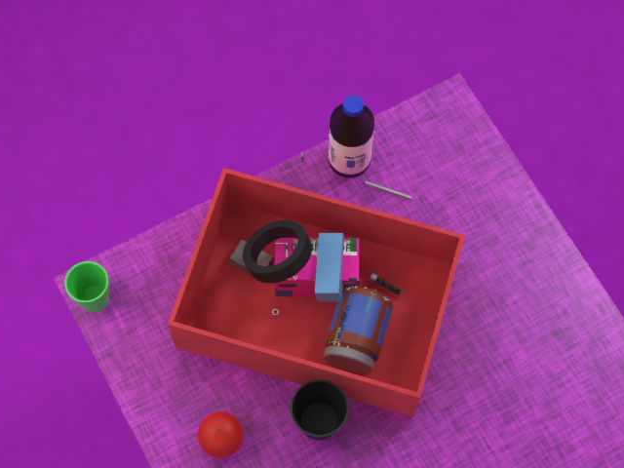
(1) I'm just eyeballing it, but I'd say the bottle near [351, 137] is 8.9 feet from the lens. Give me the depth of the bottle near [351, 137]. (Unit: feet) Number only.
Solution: 6.5
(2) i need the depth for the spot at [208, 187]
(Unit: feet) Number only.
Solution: 9.4
